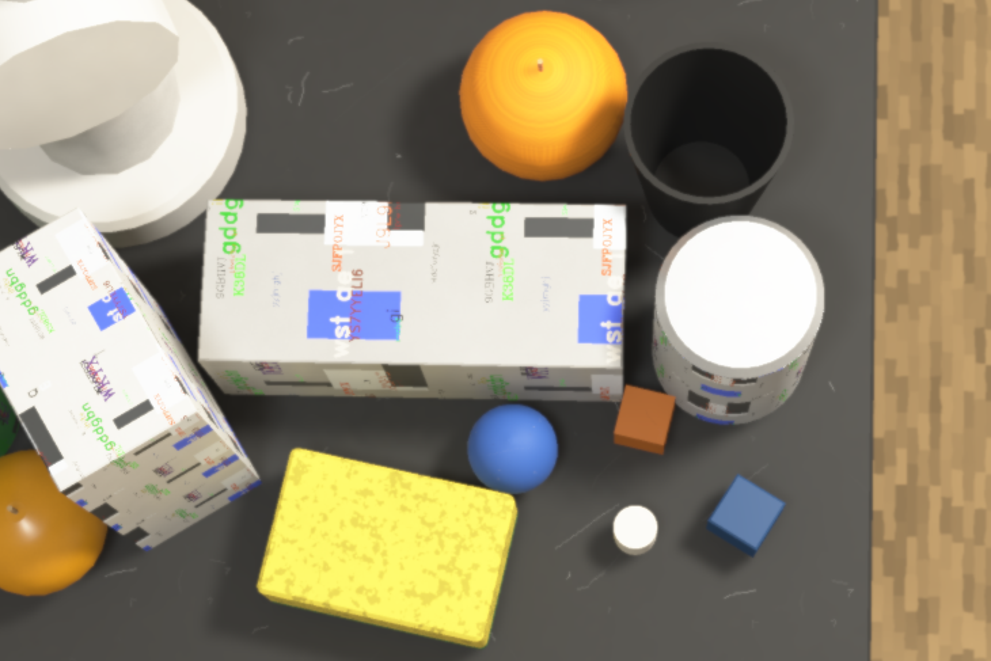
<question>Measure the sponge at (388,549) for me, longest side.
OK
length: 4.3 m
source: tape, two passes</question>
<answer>4.3 m can't be right. It looks like about 4.3 inches.</answer>
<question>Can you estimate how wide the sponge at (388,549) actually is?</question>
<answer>2.8 inches</answer>
